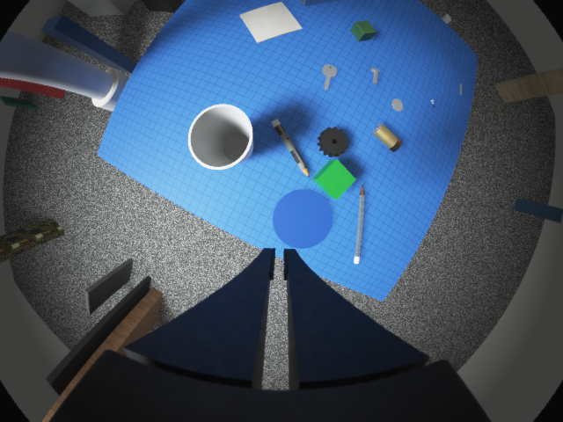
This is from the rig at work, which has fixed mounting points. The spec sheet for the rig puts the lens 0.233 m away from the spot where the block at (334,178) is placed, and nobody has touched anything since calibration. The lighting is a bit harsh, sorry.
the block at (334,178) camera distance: 0.233 m.
